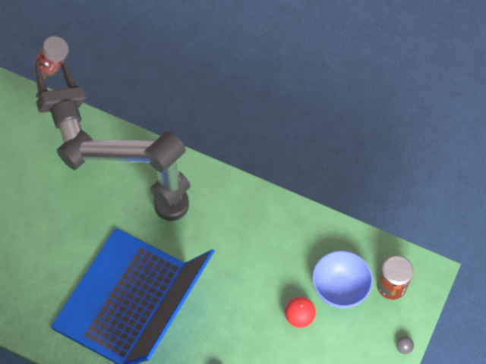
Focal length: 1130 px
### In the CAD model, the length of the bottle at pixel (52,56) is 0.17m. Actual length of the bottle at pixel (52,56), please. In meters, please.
0.17m.

